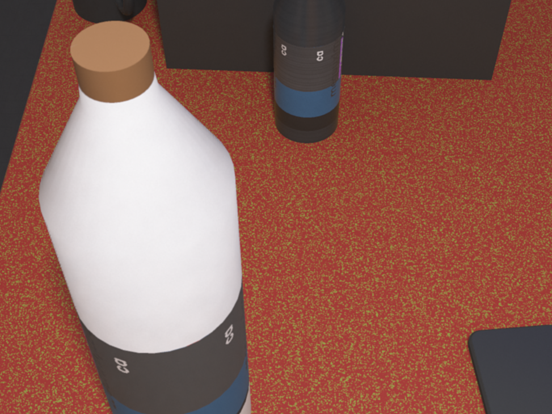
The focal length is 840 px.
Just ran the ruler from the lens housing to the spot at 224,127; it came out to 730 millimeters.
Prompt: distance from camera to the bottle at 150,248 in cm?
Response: around 35.2 centimeters

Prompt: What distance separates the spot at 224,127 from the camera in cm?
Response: 73 centimeters

